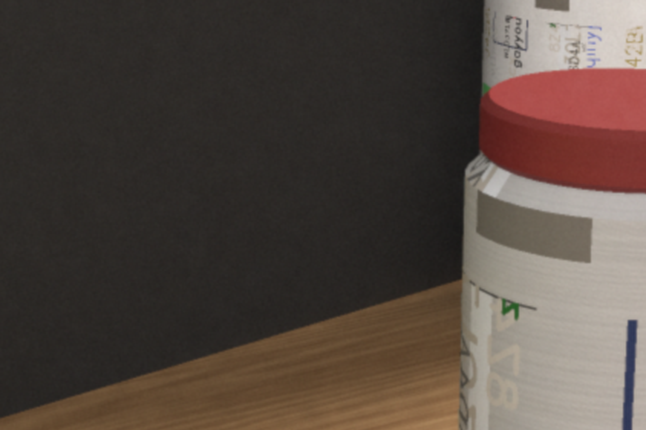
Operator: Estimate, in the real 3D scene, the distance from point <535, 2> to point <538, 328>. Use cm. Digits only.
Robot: 20.9
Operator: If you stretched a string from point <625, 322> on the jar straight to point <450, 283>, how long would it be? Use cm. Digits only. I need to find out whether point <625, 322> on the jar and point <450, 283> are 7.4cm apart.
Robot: 26.5
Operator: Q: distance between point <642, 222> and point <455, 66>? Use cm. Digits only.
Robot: 25.8
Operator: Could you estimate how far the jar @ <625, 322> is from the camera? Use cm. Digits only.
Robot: 52.1
